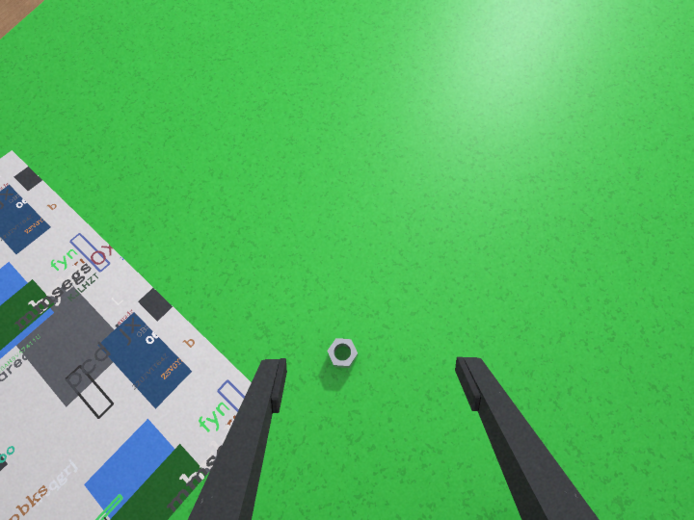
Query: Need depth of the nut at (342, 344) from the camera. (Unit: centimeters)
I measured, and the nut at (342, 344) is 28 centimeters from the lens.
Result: 28 centimeters
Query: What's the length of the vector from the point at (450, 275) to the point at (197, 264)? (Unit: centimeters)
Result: 19.9 centimeters
